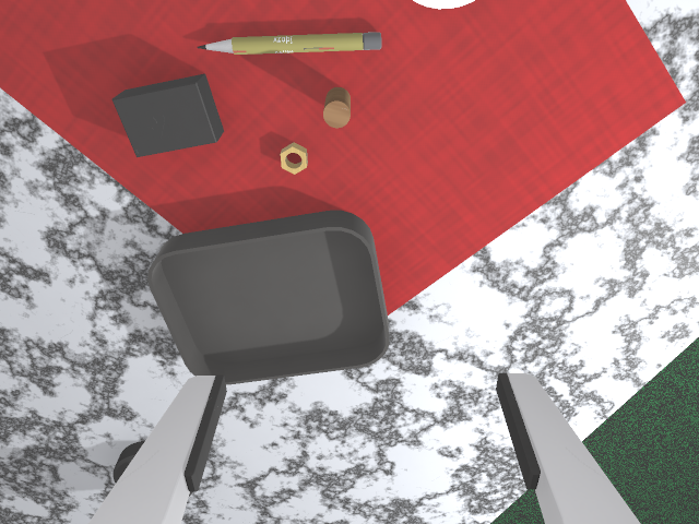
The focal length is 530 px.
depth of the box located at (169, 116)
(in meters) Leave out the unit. 0.369
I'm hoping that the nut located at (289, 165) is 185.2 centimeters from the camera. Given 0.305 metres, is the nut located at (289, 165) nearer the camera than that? No
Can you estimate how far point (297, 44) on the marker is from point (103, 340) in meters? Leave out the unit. 0.336
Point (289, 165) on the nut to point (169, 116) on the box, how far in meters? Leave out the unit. 0.092
